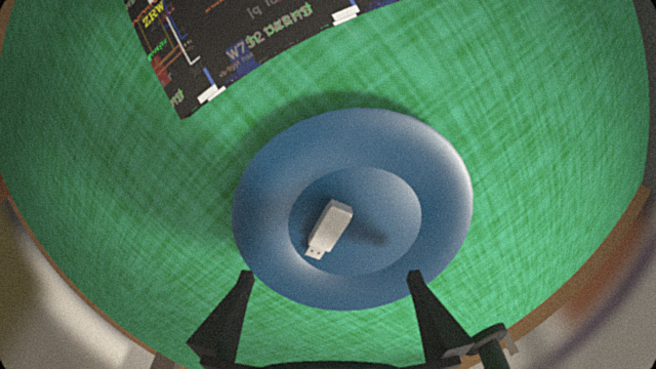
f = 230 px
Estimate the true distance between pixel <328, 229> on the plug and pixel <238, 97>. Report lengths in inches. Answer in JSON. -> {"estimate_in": 4}
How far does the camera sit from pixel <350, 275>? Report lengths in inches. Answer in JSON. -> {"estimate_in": 7.3}
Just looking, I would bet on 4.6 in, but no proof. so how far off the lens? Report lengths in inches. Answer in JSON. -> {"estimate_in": 7.3}
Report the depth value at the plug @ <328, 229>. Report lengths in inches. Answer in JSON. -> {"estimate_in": 5.9}
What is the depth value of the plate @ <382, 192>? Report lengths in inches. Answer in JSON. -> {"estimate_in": 5.9}
